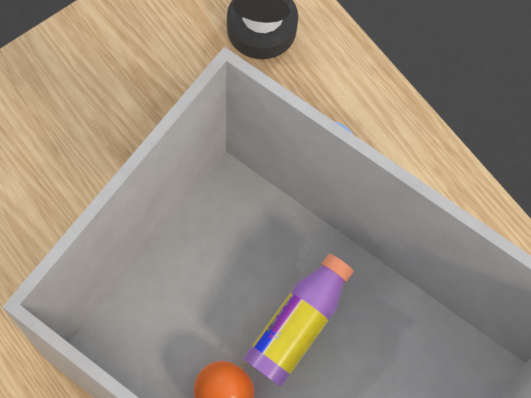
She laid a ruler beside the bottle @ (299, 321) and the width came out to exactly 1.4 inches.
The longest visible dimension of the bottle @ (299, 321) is 4.2 inches.
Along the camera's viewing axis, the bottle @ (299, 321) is 32.1 inches out.
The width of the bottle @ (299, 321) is 1.4 inches.
